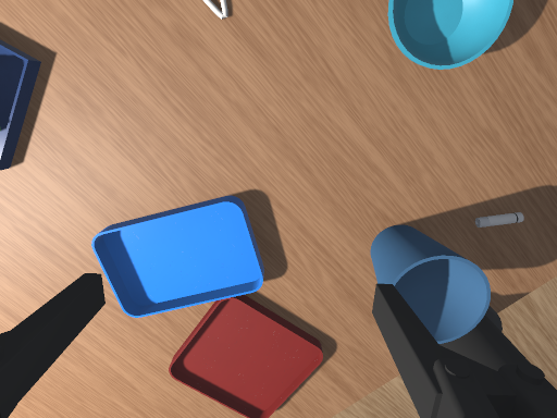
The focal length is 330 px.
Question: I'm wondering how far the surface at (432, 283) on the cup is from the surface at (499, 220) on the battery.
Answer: about 9.7 centimeters

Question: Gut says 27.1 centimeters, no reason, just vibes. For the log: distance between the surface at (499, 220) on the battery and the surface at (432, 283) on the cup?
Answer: about 9.7 centimeters

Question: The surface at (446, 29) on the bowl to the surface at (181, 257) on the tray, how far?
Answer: about 34.1 centimeters

